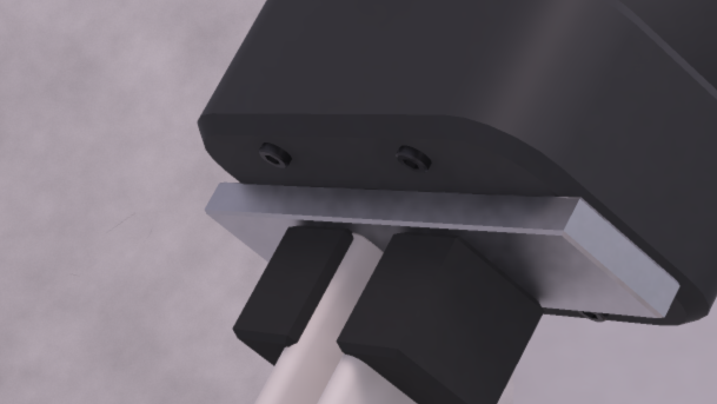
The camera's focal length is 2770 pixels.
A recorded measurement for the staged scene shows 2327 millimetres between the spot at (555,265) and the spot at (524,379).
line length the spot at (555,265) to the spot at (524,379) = 2327 millimetres
